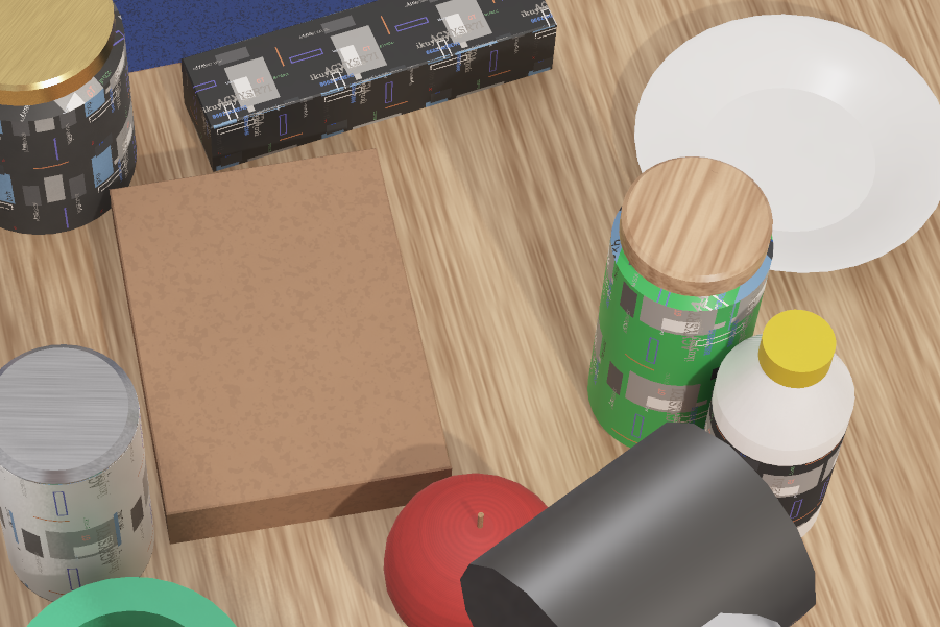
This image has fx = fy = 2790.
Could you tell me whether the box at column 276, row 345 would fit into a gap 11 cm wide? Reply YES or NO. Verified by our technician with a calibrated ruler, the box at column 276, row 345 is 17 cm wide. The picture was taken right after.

NO

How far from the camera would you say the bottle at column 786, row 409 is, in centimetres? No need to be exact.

153 cm from the camera.

